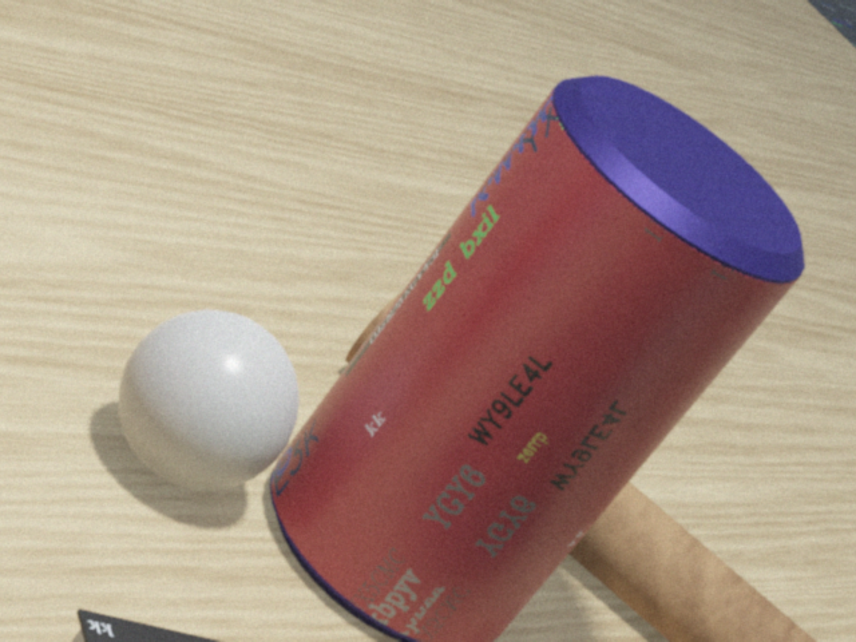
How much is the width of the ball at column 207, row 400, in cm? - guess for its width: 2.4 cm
3.9
